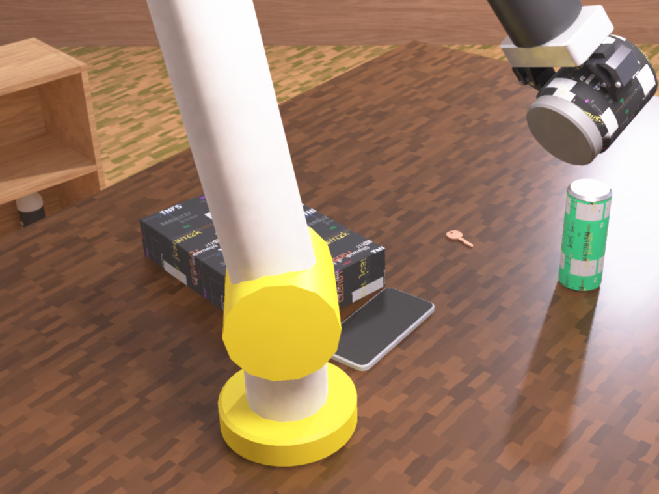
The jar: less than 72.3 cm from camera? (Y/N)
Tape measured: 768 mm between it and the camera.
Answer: N
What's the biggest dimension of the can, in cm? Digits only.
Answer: 12.7
